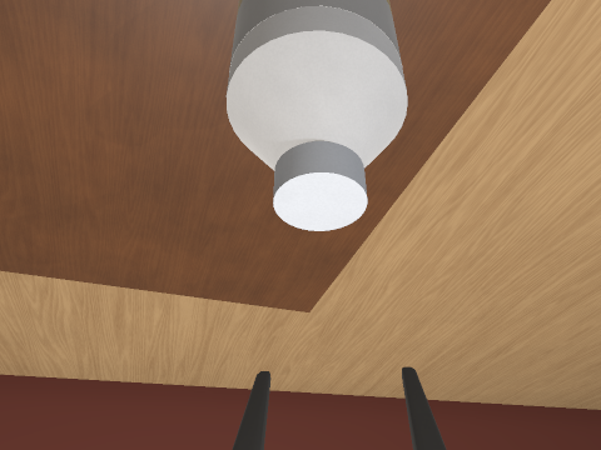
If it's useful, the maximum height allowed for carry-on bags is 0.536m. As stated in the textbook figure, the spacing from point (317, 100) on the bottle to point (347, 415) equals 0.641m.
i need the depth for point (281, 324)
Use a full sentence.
The camera depth at point (281, 324) is 0.521m.
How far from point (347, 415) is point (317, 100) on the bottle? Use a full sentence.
A string stretched from point (317, 100) on the bottle to point (347, 415) would measure 0.641m.
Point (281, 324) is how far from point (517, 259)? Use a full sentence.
The direct distance between point (517, 259) and point (281, 324) works out to 0.245m.
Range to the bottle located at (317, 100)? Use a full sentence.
Seen from the camera, the bottle located at (317, 100) lies at a depth of 0.143m.
